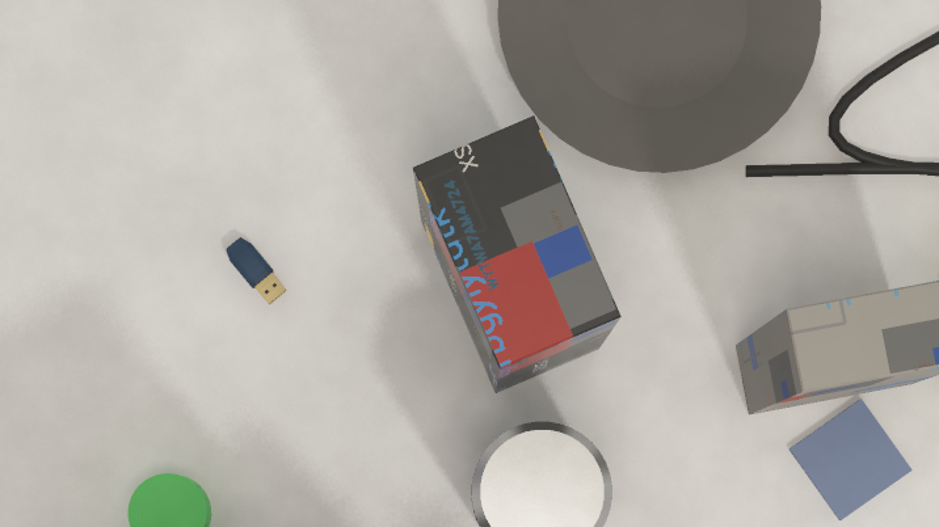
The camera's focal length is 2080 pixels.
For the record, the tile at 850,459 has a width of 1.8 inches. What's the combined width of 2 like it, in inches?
Going by the figure you gave, it's 3.6 inches.
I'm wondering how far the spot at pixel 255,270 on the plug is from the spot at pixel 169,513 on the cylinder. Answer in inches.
It comes to 5.3 inches.
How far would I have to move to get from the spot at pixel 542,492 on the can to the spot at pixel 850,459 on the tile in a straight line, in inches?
I get 8.1 inches.
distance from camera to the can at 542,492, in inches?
38.6 inches from the camera.
